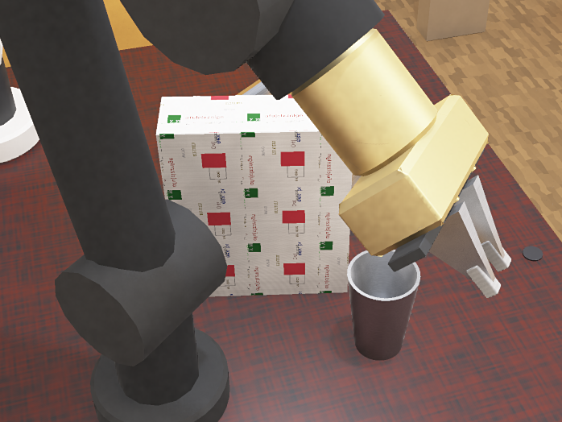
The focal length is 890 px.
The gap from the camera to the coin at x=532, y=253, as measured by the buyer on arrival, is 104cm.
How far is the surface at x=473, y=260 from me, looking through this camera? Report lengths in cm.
51cm
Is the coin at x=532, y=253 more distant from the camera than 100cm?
Yes
